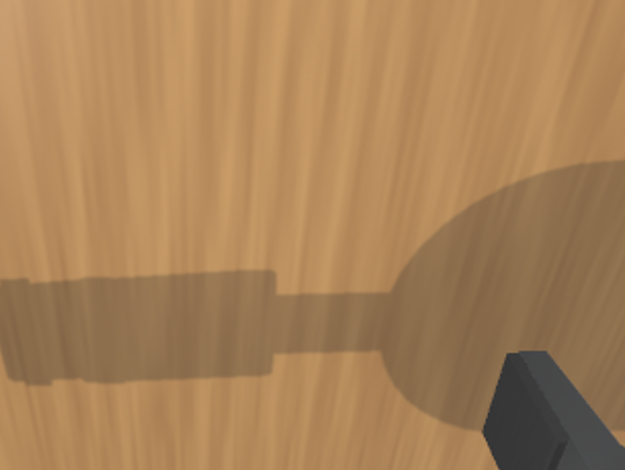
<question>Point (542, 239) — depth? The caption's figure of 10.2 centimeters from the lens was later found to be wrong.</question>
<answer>About 12.1 centimeters.</answer>
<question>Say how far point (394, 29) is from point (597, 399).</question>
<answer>About 10.8 centimeters.</answer>
